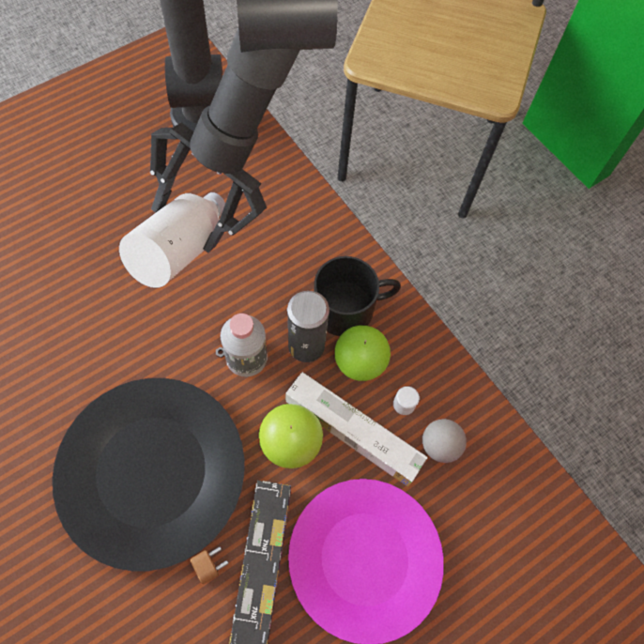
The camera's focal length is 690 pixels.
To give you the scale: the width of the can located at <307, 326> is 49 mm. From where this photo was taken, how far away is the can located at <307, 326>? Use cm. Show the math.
Physical size ≈ 4.9 cm (given)
Opposite edges: (288, 326), (327, 326)
Size in the image = 327 - 288 = 39 px
Depth = focal length · physical size / size in the image = 690 · 4.9 / 39 = 86.7 cm
